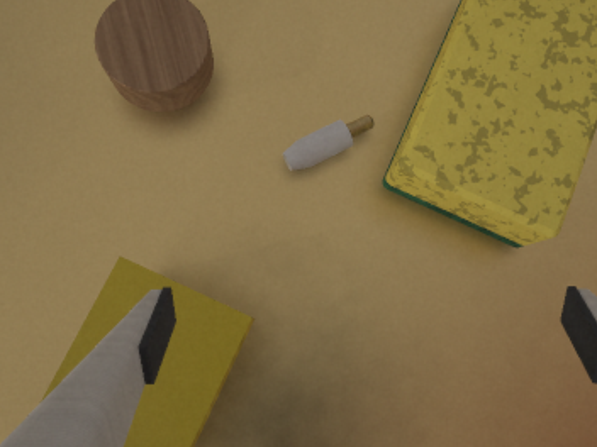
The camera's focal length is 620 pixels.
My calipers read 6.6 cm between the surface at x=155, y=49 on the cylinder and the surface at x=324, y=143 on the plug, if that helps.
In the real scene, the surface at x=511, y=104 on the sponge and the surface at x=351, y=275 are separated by 8.1 cm, point to point.
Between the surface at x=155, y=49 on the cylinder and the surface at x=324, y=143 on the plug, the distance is 6.6 cm.
